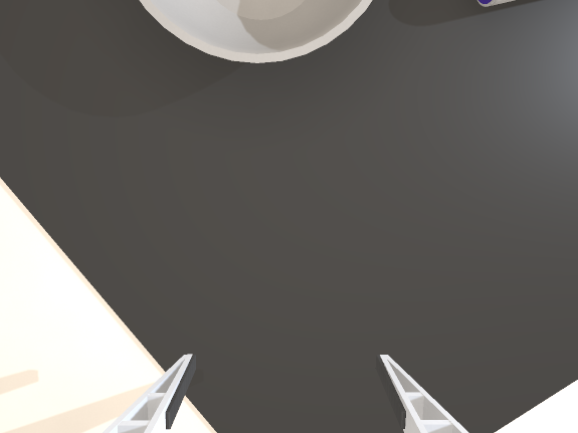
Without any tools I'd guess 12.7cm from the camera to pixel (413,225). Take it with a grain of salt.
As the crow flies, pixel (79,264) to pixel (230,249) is 7cm.
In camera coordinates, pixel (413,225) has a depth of 17.6cm.
